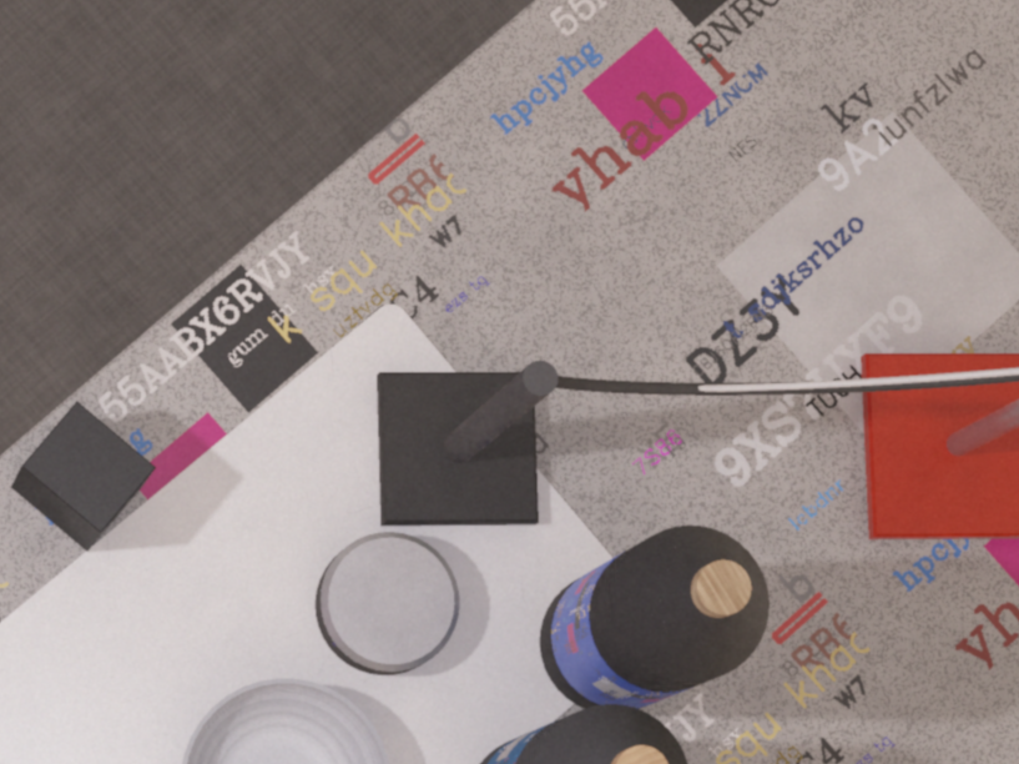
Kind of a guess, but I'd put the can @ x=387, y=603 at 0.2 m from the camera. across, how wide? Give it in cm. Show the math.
Depth ≈ 265.1 cm
Edges: (336, 655), (438, 552)
Size in the image = √((438 − 336)² + (655 − 552)²) = 145 px
Focal length ≈ 4390 px
True size = depth × size in the image / focal length = 265.1 × 145 / 4390 = 8.8 cm
